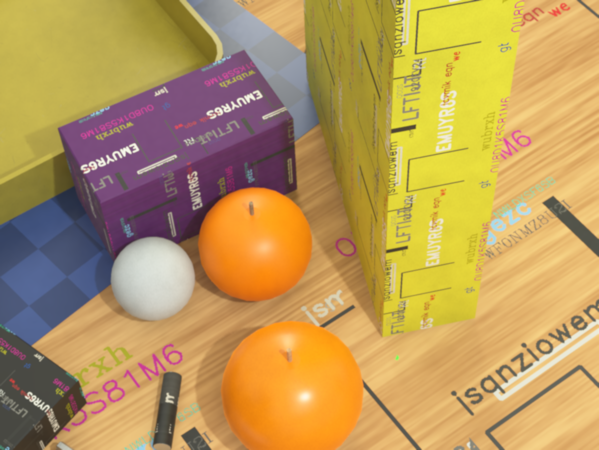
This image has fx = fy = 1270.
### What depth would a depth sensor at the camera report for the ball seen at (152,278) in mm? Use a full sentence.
The distance from the camera to the ball seen at (152,278) is 704 mm.

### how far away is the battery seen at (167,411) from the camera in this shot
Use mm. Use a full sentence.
The depth of the battery seen at (167,411) is 694 mm.

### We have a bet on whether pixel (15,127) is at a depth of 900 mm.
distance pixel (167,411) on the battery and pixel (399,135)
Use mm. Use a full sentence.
From pixel (167,411) on the battery to pixel (399,135) it is 218 mm.

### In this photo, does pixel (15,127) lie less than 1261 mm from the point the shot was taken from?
Yes.

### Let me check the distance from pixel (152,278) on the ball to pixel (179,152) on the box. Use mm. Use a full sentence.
A straight line from pixel (152,278) on the ball to pixel (179,152) on the box would be 74 mm long.

